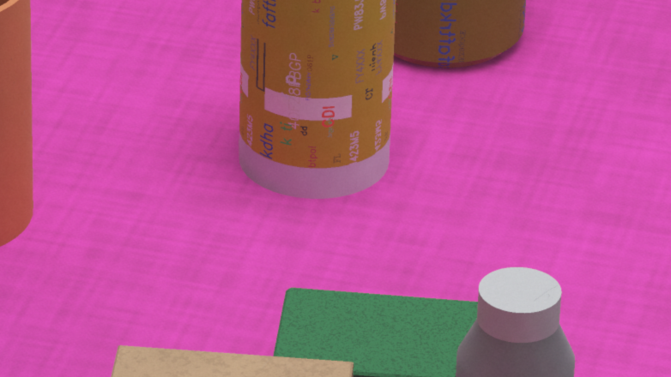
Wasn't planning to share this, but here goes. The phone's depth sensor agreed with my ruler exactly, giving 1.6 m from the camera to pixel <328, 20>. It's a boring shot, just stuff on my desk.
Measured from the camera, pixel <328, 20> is 1.6 m away.
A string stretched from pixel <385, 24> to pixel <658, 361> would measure 0.2 m.
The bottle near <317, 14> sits 1.6 m from the camera.
